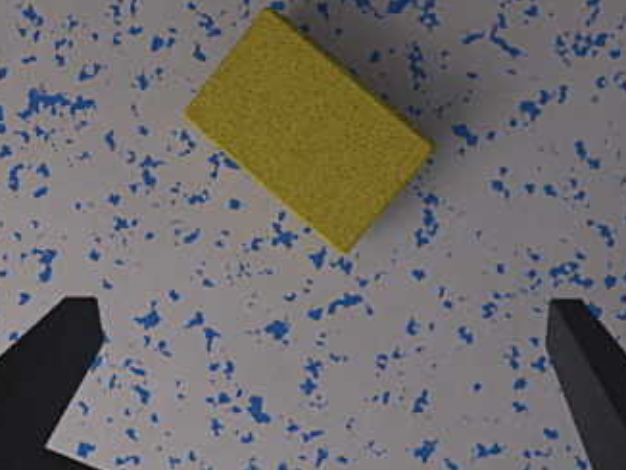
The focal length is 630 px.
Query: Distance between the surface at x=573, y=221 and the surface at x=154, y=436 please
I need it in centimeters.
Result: 25.9 cm
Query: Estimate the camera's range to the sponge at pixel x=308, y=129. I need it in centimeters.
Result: 30.5 cm
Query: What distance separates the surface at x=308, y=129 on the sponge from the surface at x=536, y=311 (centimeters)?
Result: 15 cm
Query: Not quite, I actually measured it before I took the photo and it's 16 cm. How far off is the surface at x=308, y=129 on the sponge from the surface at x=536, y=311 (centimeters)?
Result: 16 cm
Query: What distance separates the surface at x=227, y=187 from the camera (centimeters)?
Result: 37.4 cm
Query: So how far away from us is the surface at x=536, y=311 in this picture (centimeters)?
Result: 34.9 cm
